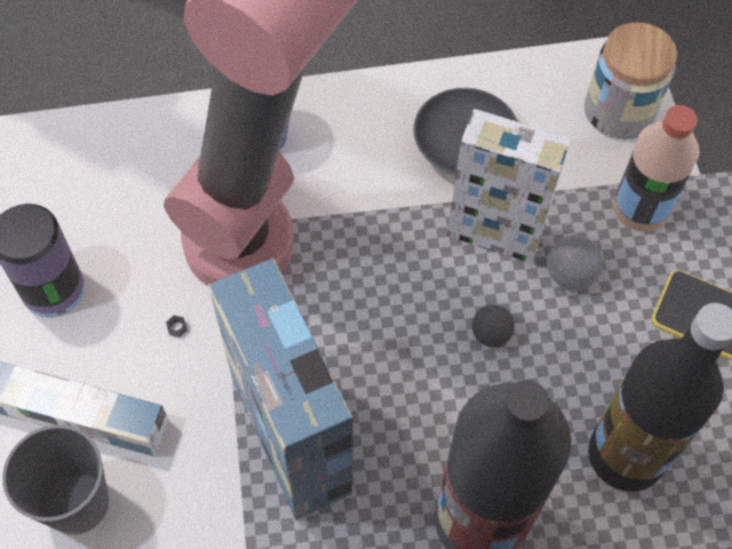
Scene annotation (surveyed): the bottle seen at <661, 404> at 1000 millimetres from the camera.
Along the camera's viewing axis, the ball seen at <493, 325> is 1231 millimetres out.
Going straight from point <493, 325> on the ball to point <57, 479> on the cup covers 497 millimetres.
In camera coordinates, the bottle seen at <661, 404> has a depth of 1000 millimetres.
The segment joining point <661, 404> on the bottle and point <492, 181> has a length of 322 millimetres.
